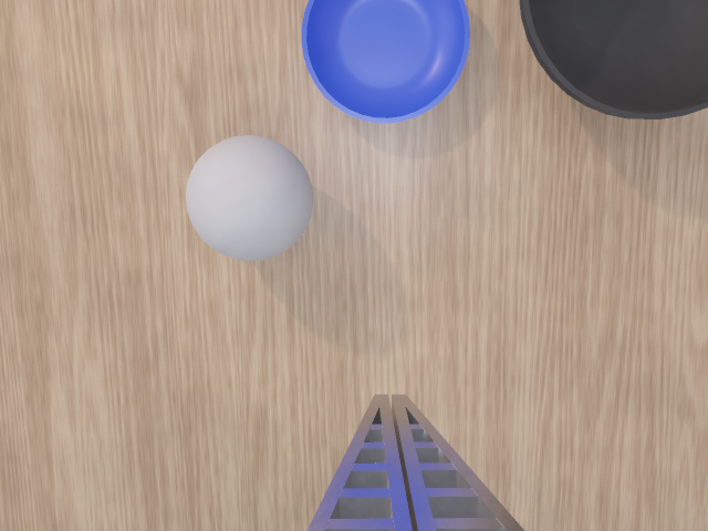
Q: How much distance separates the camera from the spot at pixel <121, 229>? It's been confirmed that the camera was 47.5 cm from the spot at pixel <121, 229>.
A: 47.5 cm
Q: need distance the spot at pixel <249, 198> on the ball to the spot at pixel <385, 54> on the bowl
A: about 17.7 cm
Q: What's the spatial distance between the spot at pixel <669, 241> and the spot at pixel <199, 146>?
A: about 41.6 cm
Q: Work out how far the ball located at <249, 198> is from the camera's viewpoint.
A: about 37.3 cm
